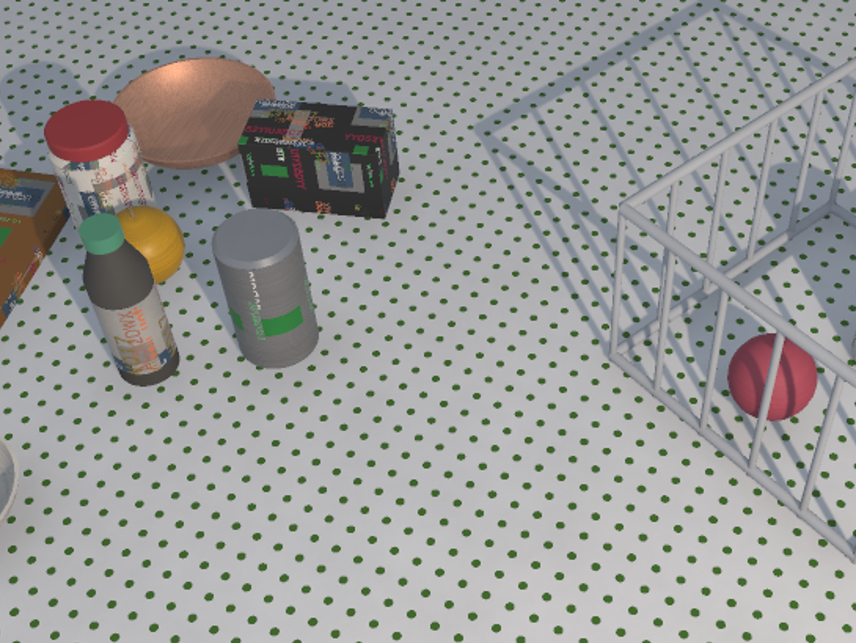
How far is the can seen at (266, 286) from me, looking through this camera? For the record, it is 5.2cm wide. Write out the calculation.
Real span = 5.2 cm (given)
Endpoints: (226, 298), (307, 278)
Span in pixels = sqrt((307 - 226)**2 + (298 - 278)**2) = 83 px
Focal length ~ 1250 px
Distance from the camera = focal length * real span / span in pixels = 1250 * 5.2 / 83 = 78.3 cm
